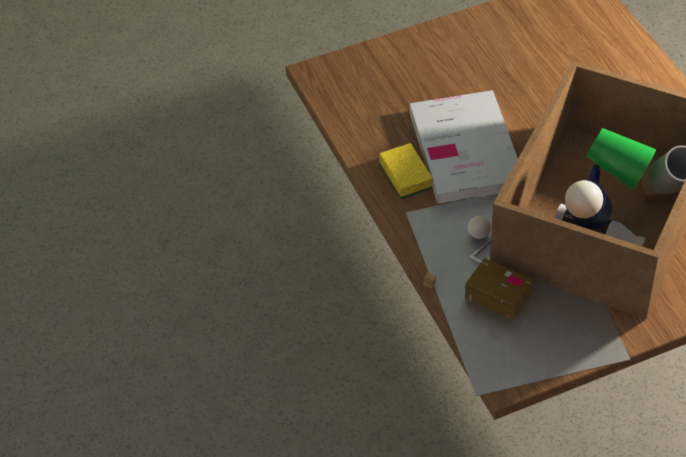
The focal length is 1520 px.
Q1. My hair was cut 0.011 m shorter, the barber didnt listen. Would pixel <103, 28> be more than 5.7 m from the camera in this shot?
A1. No

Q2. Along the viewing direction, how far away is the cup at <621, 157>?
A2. Looks like 2.7 m.

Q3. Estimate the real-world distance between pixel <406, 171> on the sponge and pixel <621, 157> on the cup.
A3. Straight line: 0.4 m.

